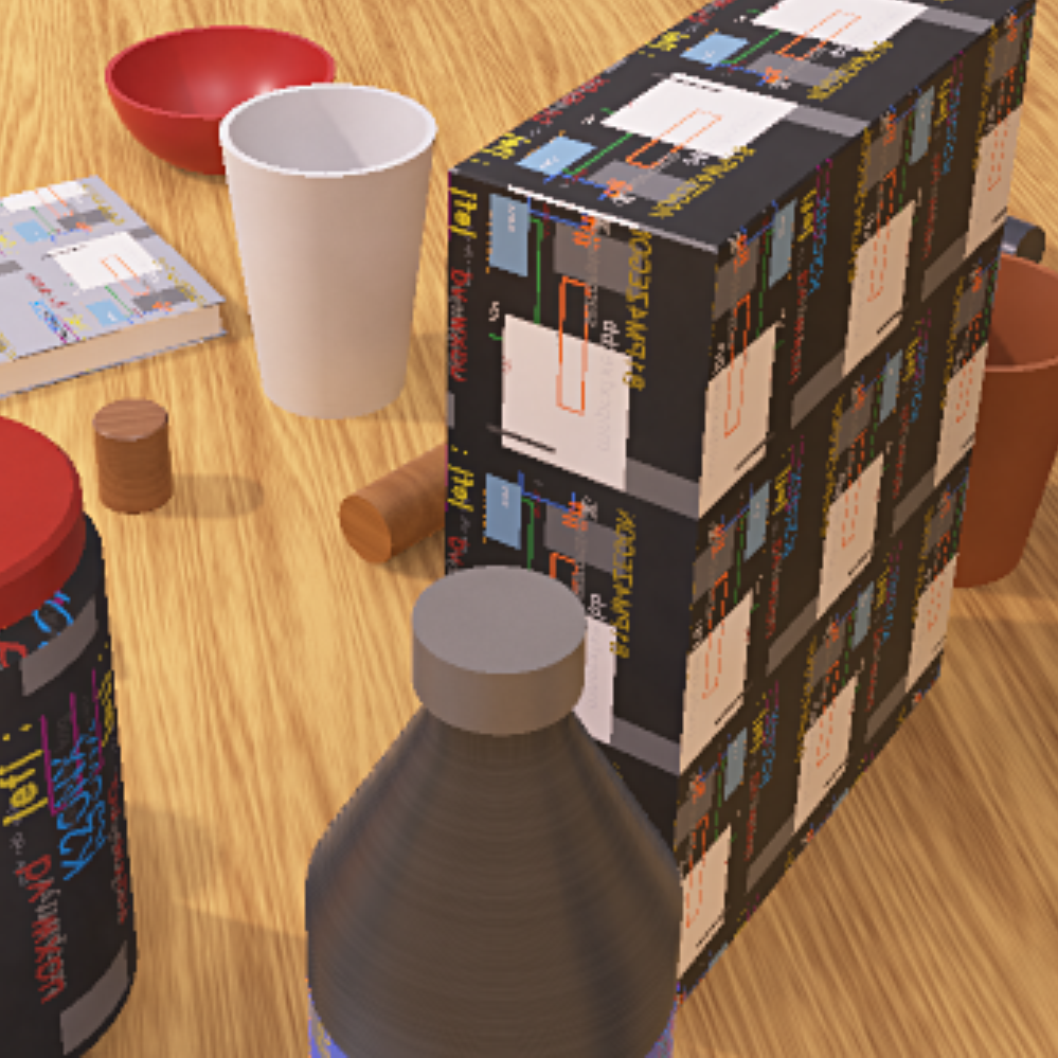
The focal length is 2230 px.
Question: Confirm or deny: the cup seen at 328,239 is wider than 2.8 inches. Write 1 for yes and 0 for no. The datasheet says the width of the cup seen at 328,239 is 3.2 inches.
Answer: 1

